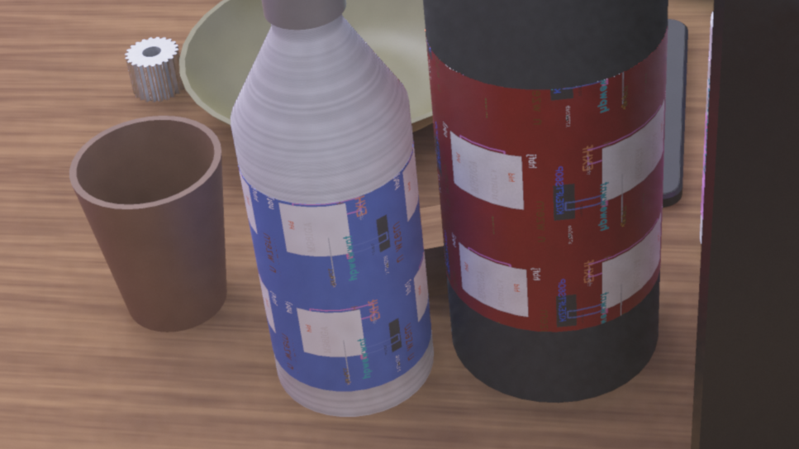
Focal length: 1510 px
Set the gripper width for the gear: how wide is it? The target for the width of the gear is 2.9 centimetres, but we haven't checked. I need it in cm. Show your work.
Distance: about 82.0 cm
Endpoints: (130, 75), (178, 65)
Size in the image = sqrt((178 - 130)^2 + (75 - 65)^2) = 49 px
Real size = distance * size in the image / focal length = 82.0 * 49 / 1510 = 2.7 cm
